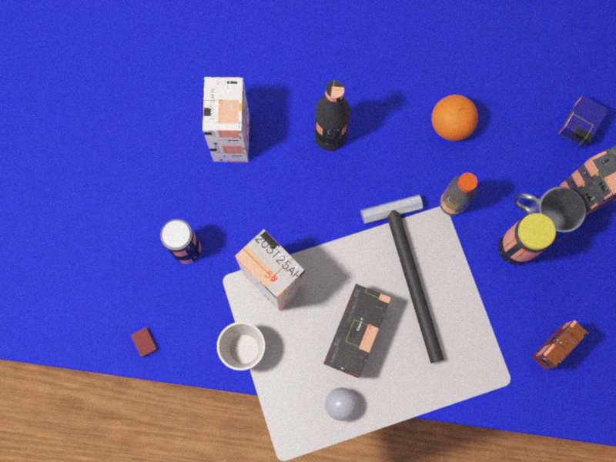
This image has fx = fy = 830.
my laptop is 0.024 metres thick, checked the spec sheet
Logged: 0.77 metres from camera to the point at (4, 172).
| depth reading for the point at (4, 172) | 0.77 metres |
